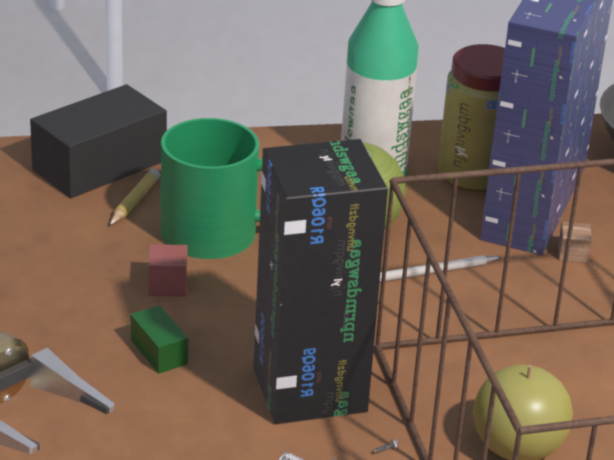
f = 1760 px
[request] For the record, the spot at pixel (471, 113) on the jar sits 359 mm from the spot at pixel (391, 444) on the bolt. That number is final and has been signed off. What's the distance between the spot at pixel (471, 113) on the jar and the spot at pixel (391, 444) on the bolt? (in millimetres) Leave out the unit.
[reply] 359
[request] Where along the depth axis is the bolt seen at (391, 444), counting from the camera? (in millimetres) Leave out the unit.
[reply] 1241
